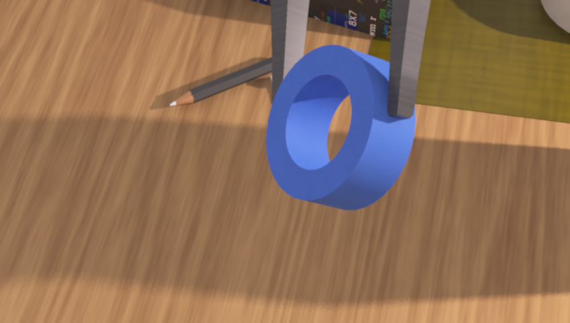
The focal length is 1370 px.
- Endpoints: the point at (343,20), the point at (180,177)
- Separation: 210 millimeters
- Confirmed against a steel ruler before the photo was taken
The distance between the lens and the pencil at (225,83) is 1094 millimeters.
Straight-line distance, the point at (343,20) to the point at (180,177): 210 millimeters.
